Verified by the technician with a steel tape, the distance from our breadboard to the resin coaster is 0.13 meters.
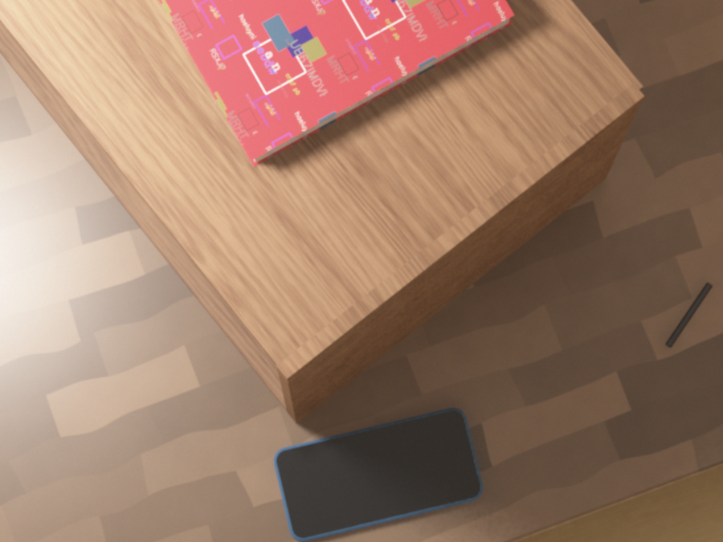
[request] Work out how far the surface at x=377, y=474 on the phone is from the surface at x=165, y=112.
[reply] They're about 0.38 meters apart.
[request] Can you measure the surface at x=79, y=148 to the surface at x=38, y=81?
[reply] 0.06 meters
